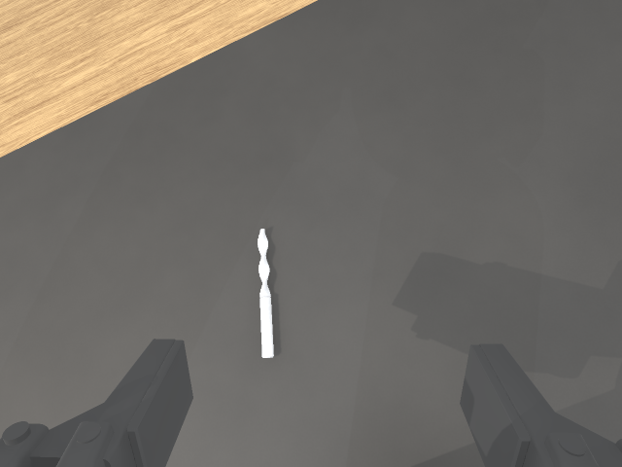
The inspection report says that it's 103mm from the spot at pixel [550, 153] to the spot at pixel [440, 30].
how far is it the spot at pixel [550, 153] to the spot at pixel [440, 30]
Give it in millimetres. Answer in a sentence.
It comes to 103mm.
